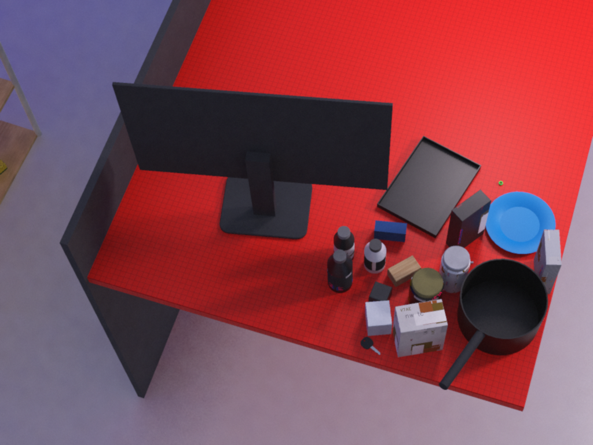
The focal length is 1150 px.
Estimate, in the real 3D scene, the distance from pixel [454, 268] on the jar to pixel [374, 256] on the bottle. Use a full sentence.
A straight line from pixel [454, 268] on the jar to pixel [374, 256] on the bottle would be 0.2 meters long.

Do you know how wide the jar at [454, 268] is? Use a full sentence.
The span of the jar at [454, 268] from edge to edge is 0.07 meters.

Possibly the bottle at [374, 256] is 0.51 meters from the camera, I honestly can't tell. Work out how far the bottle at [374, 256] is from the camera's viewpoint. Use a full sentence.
Seen from the camera, the bottle at [374, 256] lies at a depth of 2.73 meters.

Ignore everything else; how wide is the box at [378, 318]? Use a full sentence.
The true width of the box at [378, 318] is 0.06 meters.

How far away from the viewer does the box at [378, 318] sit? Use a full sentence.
The box at [378, 318] sits 2.69 meters from the camera.

